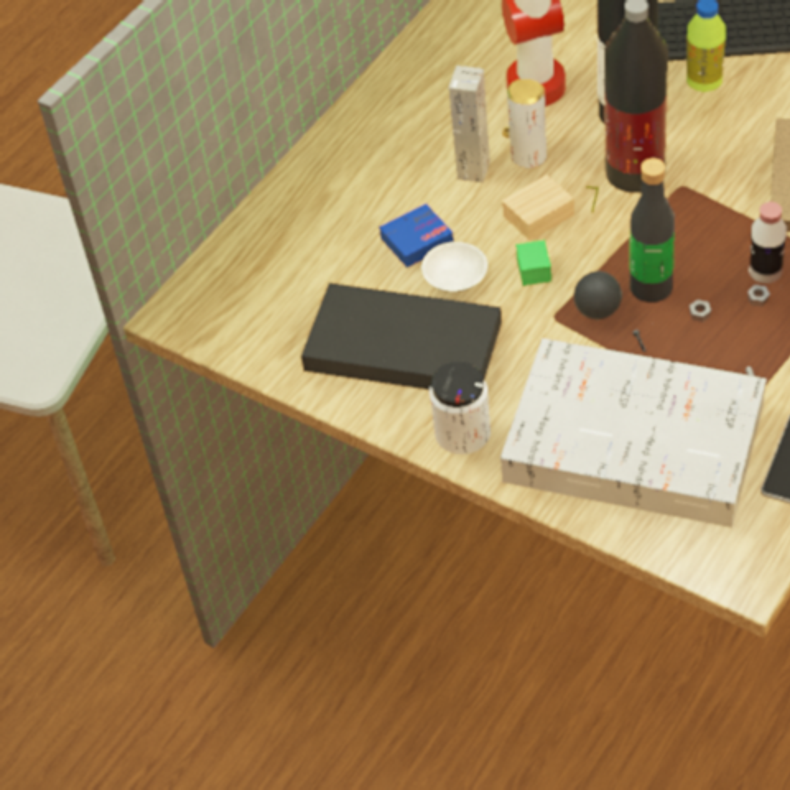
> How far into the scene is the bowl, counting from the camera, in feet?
9.1 ft
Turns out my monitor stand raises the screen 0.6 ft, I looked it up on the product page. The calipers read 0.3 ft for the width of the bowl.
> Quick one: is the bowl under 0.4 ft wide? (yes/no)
yes
